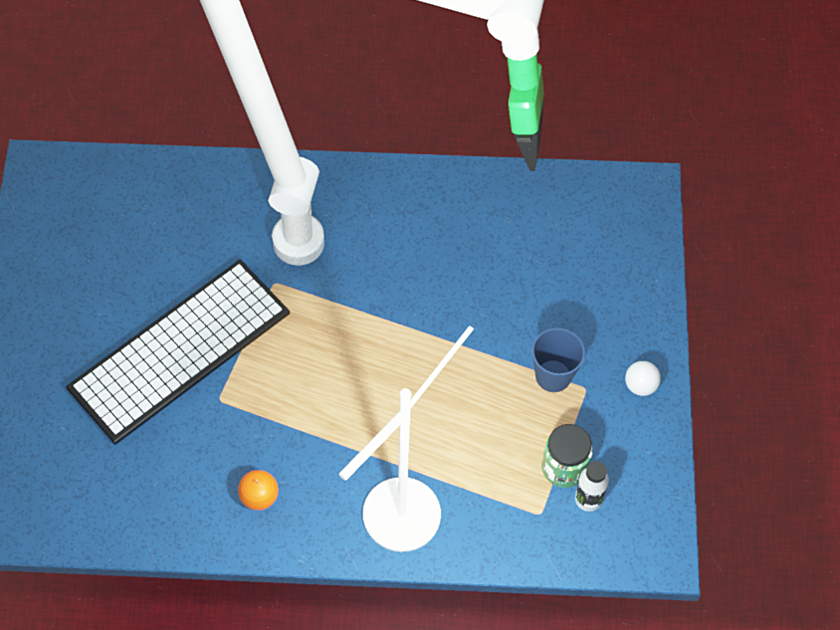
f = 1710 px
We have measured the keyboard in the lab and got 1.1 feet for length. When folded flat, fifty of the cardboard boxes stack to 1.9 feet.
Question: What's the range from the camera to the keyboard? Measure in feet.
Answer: 8.5 feet.

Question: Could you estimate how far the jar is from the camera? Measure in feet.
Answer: 7.9 feet.

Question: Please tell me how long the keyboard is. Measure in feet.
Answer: 1.1 feet.

